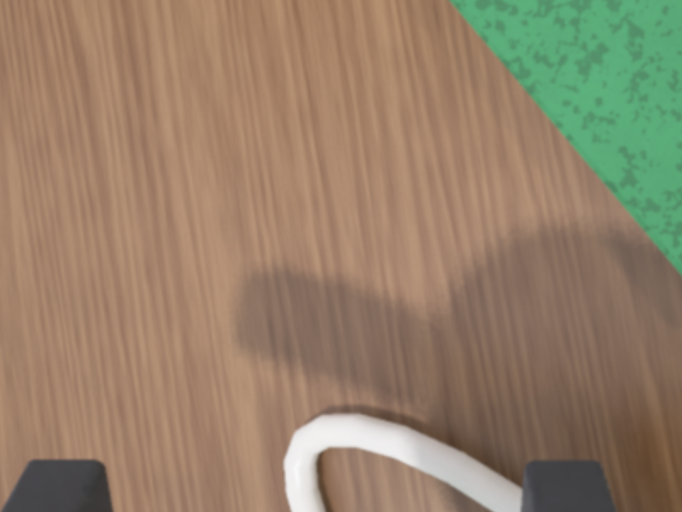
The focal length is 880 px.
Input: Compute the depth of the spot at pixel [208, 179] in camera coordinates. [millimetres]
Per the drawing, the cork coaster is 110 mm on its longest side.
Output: The spot at pixel [208, 179] is at a depth of 194 mm.
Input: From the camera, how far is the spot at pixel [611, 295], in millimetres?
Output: The distance from the camera to the spot at pixel [611, 295] is 152 mm.
